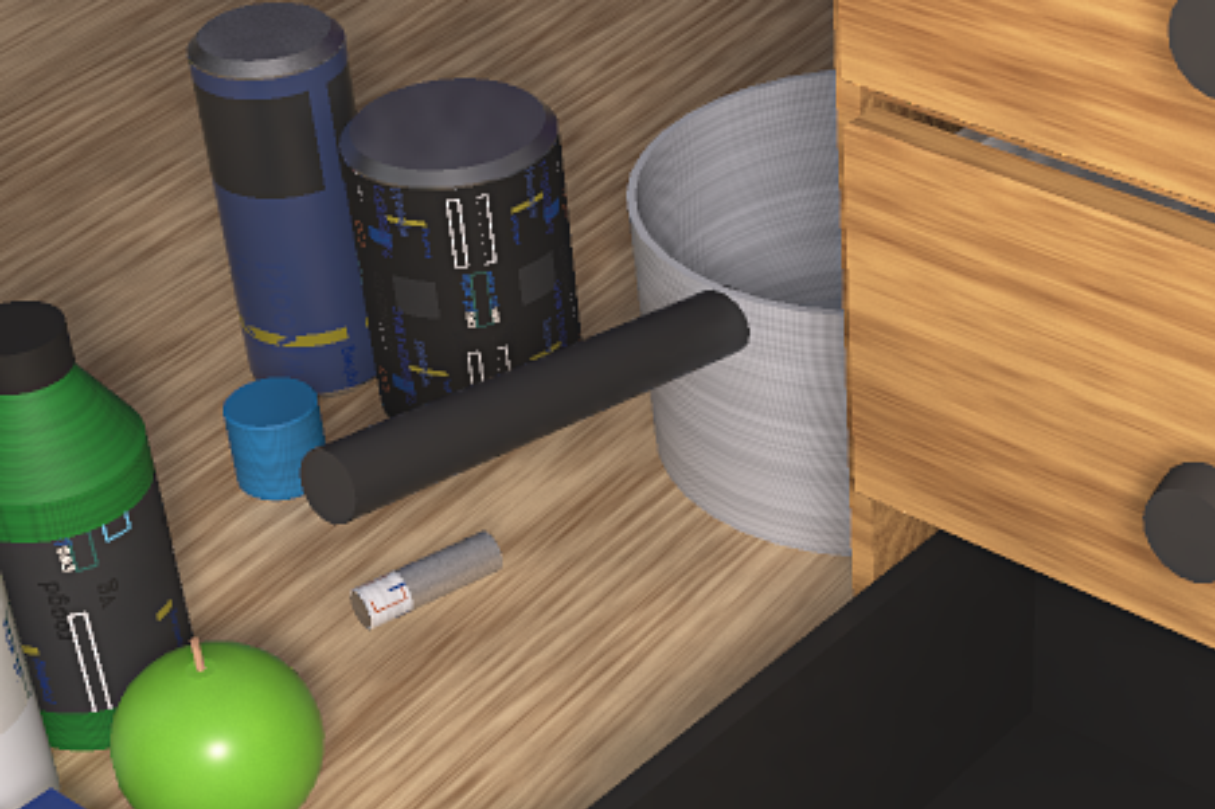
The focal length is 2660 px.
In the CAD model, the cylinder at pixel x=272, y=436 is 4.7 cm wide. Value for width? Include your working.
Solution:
True size = 4.7 cm (as stated)
No estimate is needed, so the answer is 4.7 cm.
